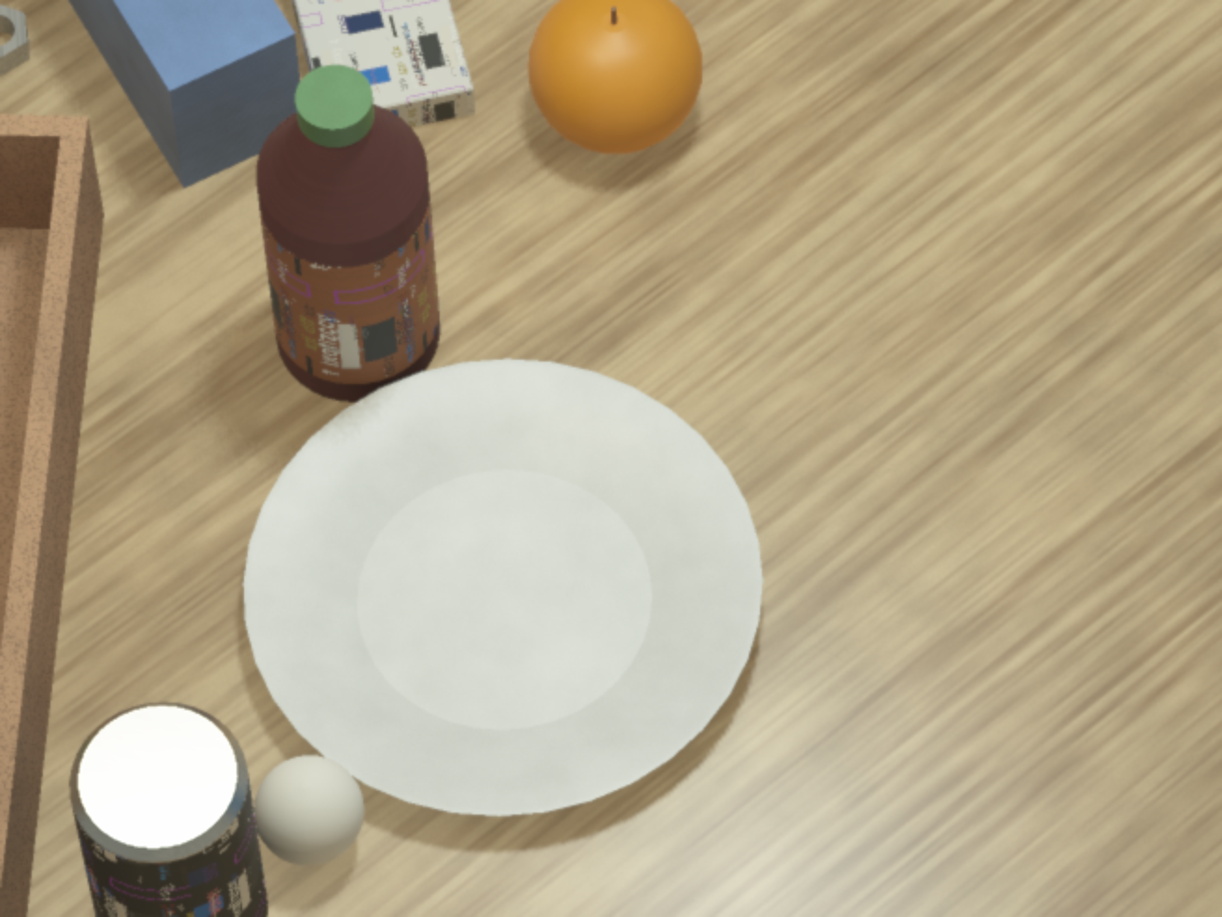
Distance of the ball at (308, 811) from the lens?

2.23 m

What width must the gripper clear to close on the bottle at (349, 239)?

0.07 m

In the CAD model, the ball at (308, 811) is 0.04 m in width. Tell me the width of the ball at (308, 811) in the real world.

0.04 m

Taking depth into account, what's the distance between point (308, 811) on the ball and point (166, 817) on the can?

0.1 m

